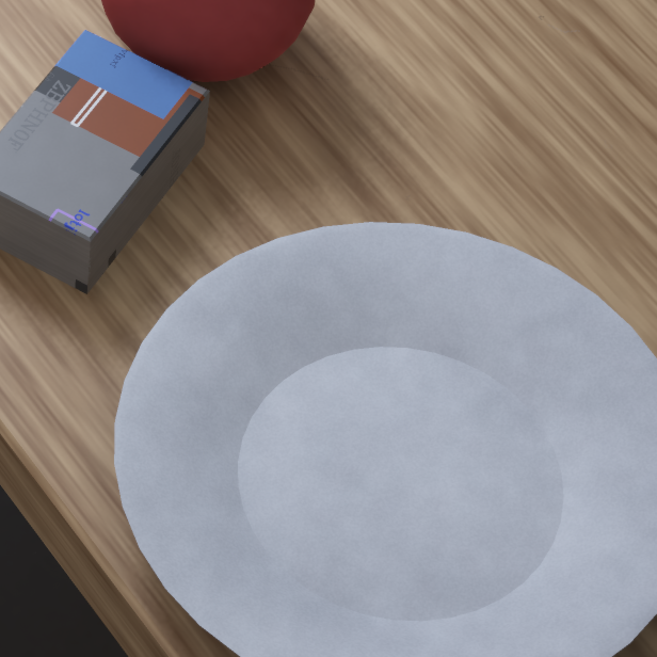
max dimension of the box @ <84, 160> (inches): 3
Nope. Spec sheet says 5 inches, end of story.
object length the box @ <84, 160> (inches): 5
